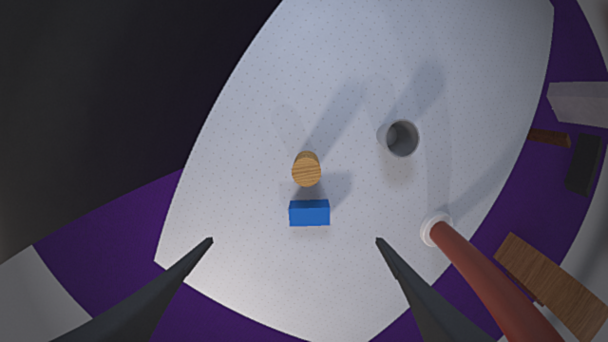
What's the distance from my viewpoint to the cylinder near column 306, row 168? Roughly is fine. 35cm.
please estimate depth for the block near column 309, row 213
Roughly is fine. Roughly 41cm.
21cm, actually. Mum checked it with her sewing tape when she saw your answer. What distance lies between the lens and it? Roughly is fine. Depth: 21cm.
